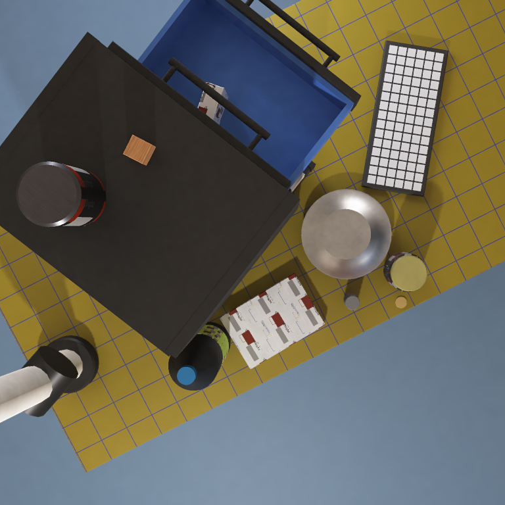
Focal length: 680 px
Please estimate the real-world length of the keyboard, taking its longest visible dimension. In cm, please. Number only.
30.2
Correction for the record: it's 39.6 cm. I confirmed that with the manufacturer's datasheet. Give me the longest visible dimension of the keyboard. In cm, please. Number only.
39.6
